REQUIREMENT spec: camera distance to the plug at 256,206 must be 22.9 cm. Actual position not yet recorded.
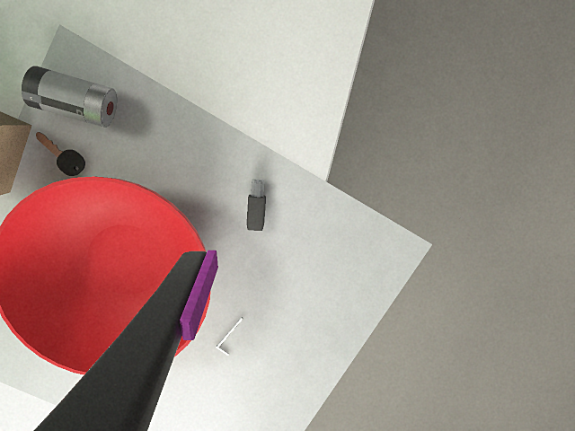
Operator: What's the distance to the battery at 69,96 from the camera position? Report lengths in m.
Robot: 0.305 meters
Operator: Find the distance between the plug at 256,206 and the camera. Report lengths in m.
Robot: 0.355 meters
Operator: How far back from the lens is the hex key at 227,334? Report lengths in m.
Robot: 0.394 meters
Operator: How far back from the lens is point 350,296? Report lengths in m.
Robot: 0.396 meters
